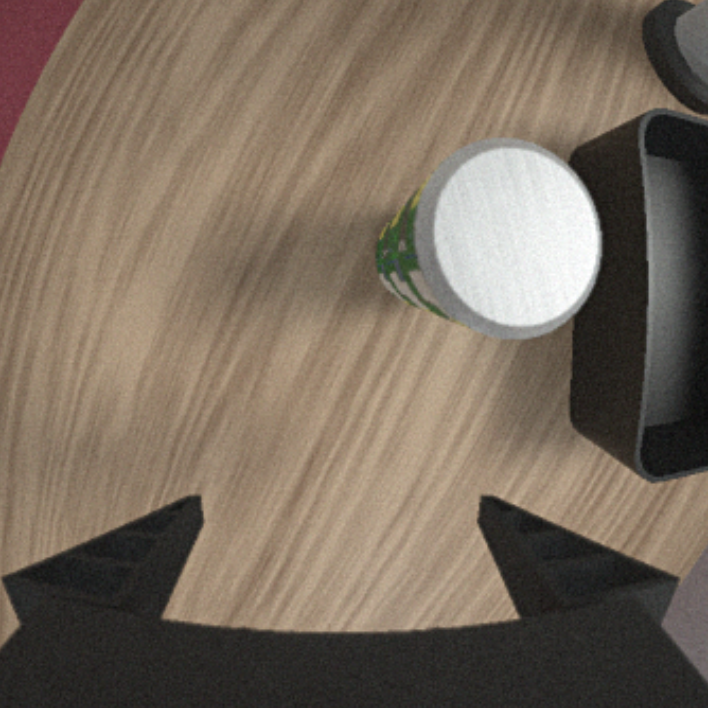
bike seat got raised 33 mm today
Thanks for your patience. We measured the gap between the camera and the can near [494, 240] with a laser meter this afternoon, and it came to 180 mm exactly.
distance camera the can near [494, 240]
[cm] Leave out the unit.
18

